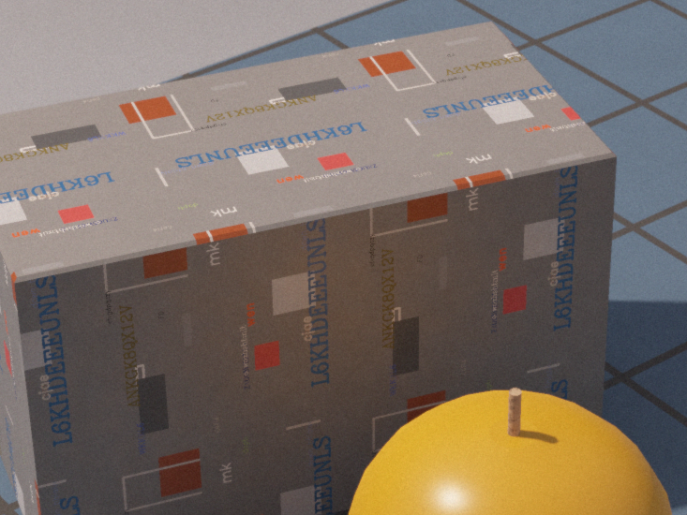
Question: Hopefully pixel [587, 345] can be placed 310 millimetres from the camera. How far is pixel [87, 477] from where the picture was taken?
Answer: 493 millimetres

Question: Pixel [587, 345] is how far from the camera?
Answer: 524 millimetres

